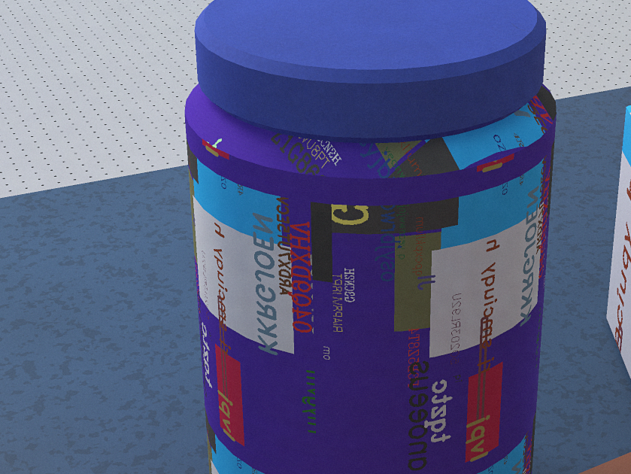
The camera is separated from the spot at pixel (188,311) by 439 millimeters.
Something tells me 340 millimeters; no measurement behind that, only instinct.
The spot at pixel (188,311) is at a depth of 439 millimeters.
